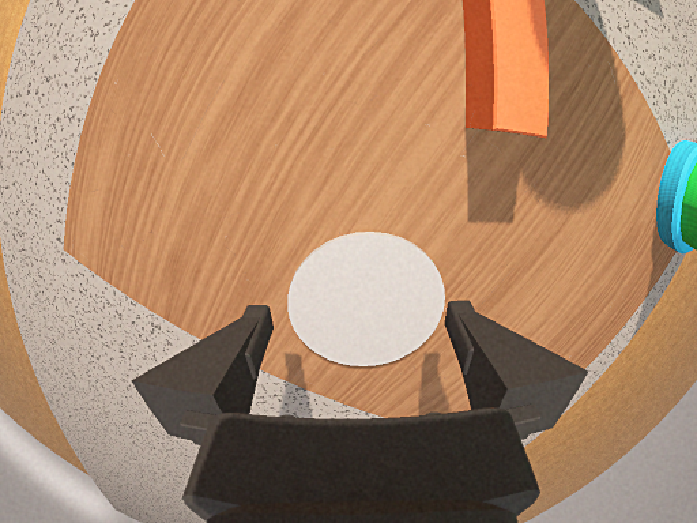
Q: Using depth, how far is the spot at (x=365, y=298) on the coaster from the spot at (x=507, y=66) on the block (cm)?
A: Just about 12.8 cm.
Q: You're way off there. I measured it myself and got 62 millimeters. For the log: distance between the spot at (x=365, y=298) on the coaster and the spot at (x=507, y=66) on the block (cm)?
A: I'll go with the given 6.2 cm.
